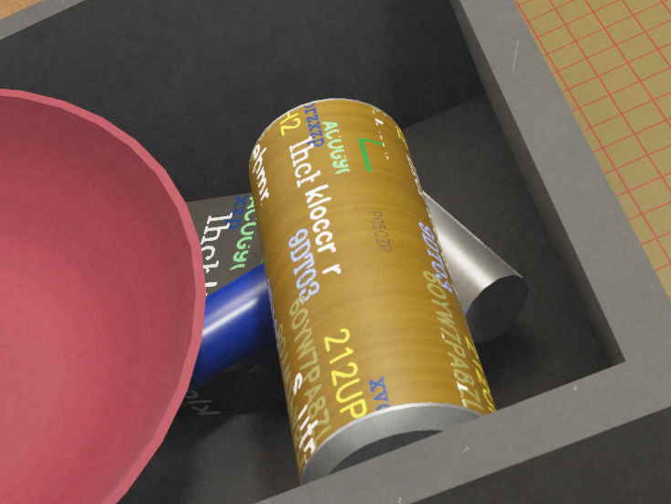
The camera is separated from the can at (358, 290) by 11.9 inches.
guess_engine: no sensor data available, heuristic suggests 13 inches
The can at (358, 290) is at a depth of 11.9 inches.
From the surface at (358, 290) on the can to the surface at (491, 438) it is 2.8 inches.
